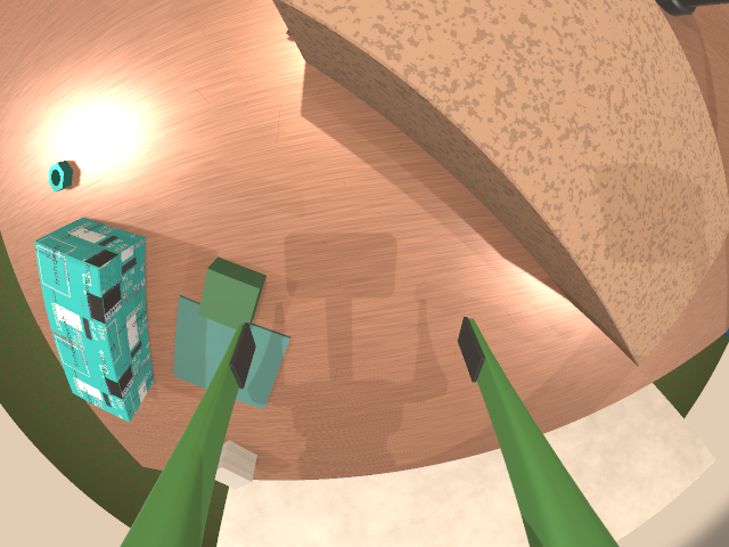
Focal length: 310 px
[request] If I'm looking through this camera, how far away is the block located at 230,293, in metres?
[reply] 0.17
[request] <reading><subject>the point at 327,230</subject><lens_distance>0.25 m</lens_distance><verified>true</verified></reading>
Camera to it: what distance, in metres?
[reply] 0.25
